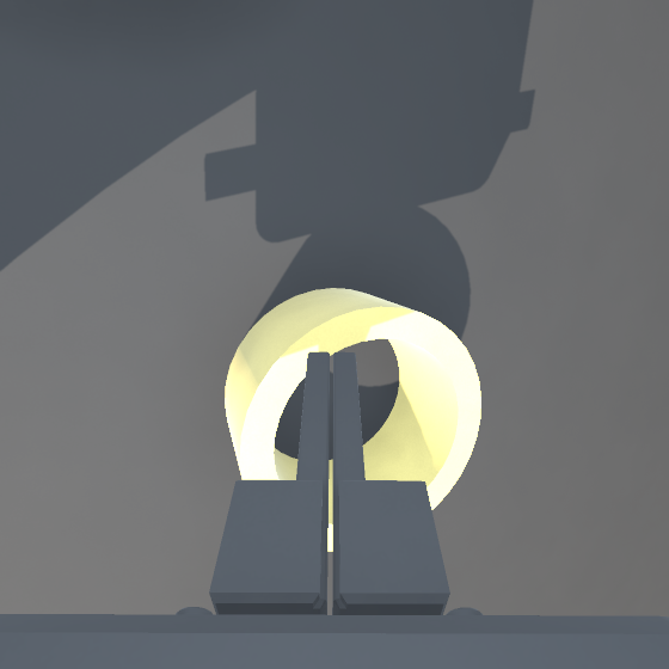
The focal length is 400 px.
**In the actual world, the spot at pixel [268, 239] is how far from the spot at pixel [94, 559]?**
0.157 m

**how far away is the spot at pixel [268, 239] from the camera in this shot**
0.168 m

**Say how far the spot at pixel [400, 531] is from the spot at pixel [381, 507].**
0.005 m

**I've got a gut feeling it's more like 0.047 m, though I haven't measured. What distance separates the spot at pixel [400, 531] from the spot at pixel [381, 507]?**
0.005 m

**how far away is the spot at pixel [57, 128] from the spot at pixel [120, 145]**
0.019 m

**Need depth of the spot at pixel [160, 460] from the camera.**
0.175 m

